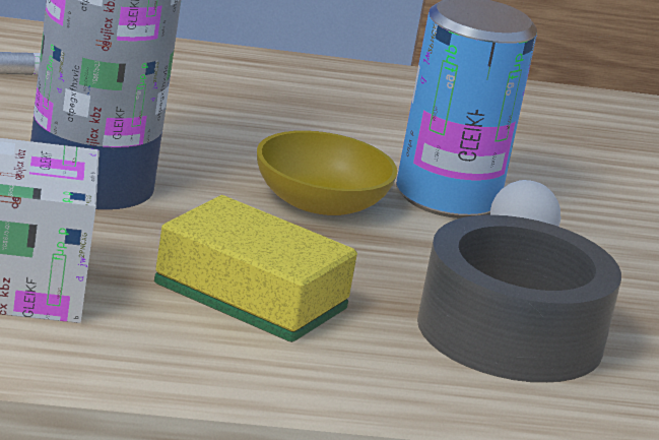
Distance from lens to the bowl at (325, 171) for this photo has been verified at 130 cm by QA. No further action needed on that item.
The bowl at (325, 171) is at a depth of 130 cm.
